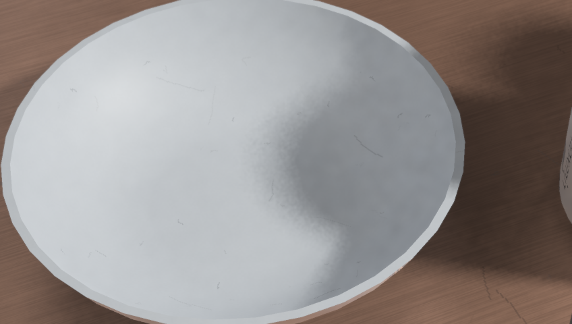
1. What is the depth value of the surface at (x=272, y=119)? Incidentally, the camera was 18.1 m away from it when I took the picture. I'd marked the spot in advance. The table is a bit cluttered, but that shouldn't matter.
I think there's been a mix-up: it looks like 18.1in, not 18.1 m.
